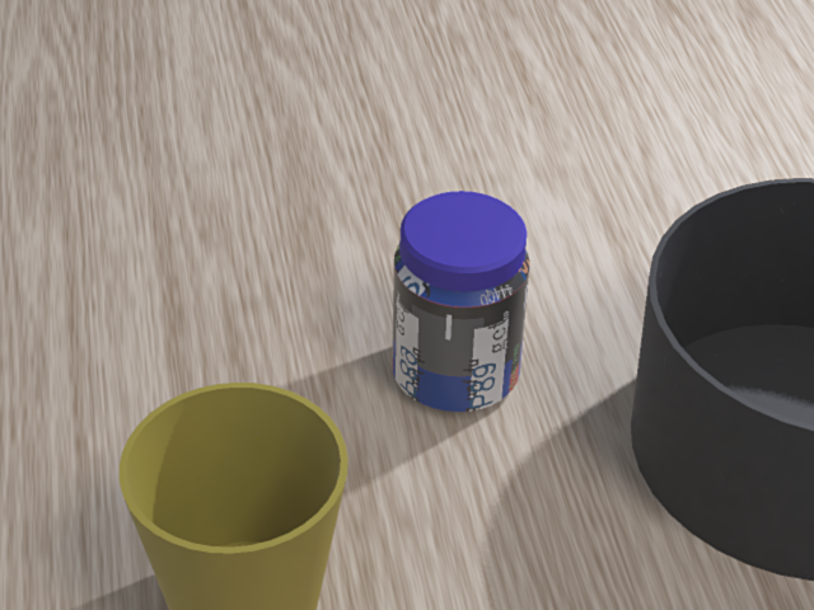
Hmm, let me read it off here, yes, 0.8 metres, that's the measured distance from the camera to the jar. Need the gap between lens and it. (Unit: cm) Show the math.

Distance from the camera = 80.0 cm (from the question)
Answer: 80.0 cm
